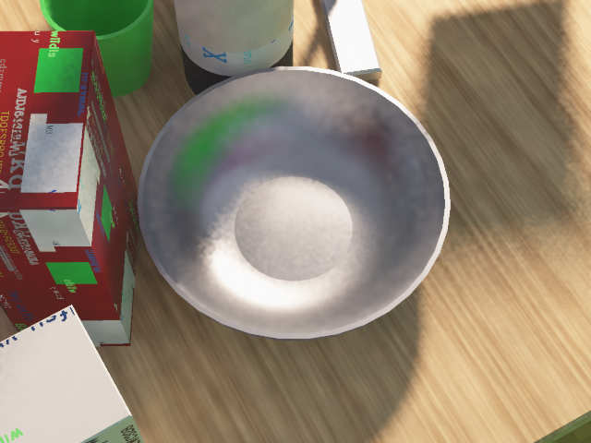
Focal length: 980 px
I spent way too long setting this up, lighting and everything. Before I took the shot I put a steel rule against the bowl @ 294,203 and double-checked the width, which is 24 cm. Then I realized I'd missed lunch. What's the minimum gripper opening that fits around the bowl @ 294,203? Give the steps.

Real size: about 24.0 cm (from the question)
No estimate is needed, so the answer is 24.0 cm.
